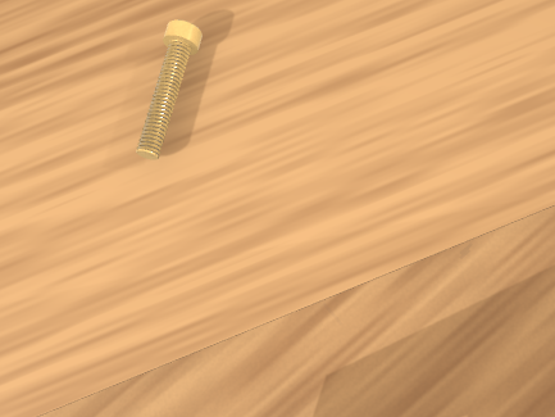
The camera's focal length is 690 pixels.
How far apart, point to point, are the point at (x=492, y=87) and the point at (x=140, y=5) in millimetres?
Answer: 97
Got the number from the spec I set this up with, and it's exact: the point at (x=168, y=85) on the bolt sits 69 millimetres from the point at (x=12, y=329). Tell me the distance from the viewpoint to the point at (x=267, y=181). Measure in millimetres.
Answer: 166
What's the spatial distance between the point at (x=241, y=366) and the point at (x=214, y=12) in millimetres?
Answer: 92
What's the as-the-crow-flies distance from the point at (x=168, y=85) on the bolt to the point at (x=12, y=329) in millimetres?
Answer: 69
